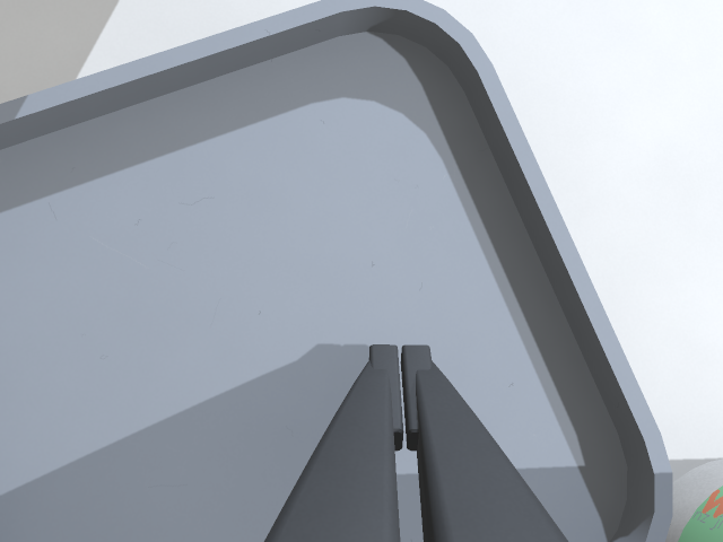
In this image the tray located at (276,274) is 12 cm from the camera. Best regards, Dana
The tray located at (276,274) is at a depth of 12 cm.
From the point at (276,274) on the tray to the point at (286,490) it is 4.2 cm.
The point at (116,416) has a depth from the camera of 11.3 cm.
